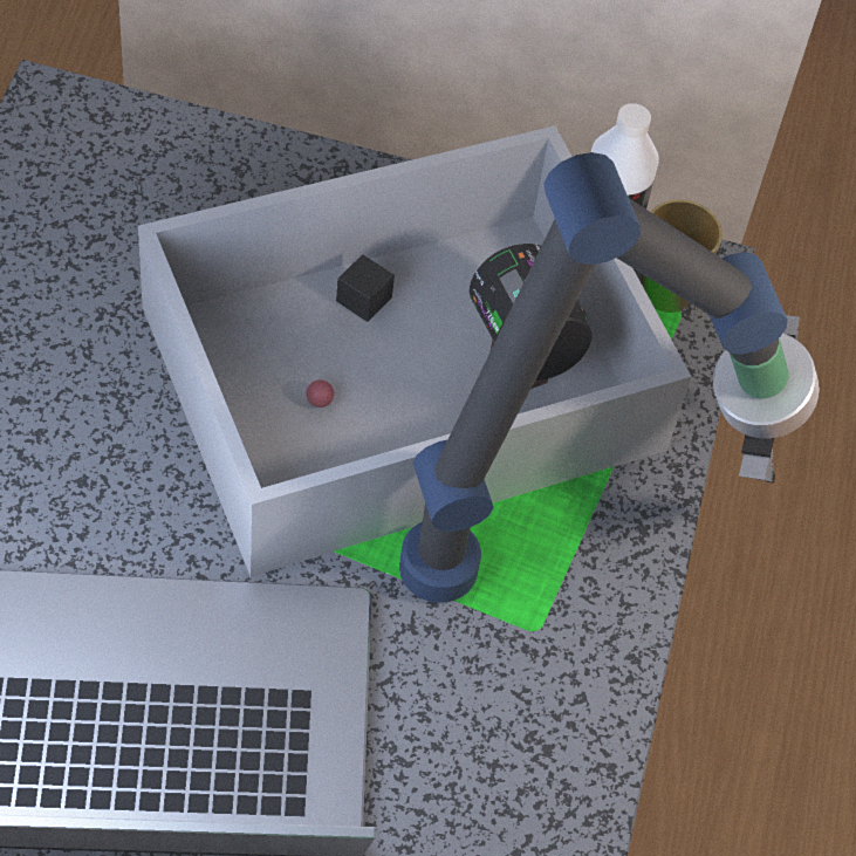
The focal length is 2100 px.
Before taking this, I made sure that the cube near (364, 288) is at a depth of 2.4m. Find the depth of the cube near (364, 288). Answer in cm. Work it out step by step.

Distance from the camera = 240.0 cm (given)
Answer: 240.0 cm
